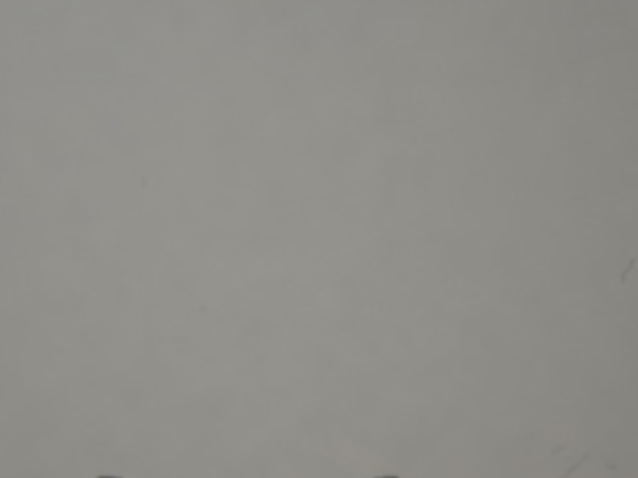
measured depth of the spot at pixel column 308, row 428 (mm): 227
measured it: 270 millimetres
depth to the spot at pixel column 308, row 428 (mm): 270
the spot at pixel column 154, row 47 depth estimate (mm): 241
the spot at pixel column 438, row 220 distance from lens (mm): 242
